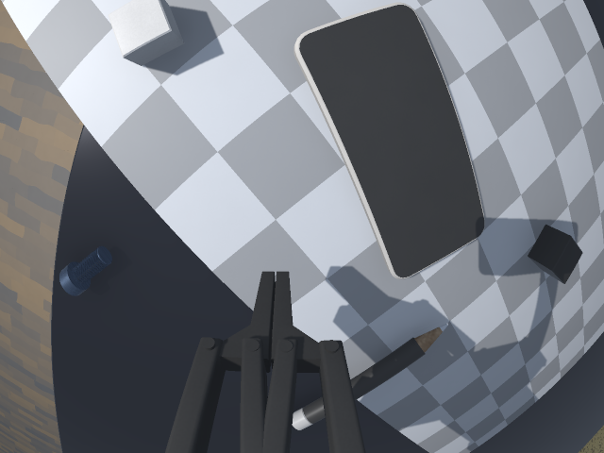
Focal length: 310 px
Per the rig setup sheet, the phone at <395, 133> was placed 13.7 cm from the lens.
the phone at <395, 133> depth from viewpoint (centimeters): 13.7
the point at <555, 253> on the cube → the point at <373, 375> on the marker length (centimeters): 14.4
